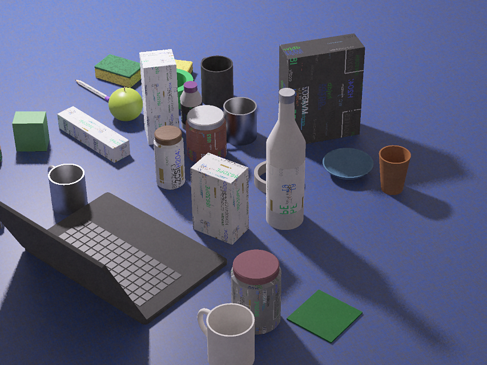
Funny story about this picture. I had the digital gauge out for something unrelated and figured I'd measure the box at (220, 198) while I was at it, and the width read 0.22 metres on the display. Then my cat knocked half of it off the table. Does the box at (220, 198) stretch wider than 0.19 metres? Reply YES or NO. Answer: YES
